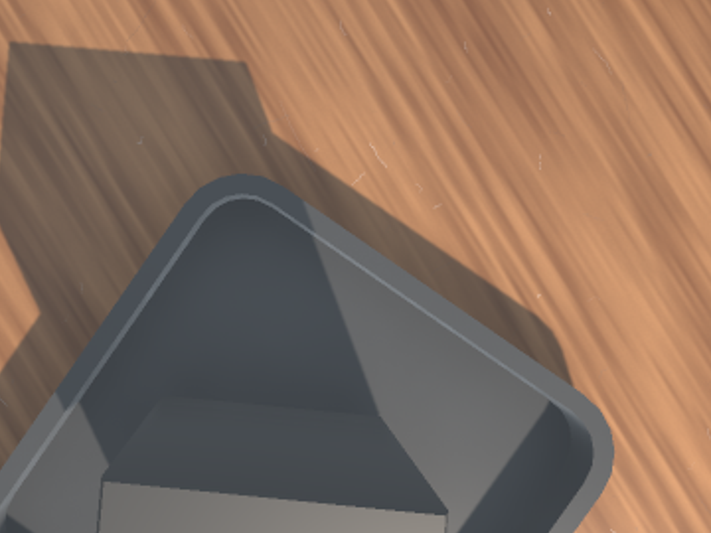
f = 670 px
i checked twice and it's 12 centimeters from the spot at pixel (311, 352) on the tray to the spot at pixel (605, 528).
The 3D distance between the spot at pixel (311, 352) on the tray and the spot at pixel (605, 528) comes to 12 centimeters.
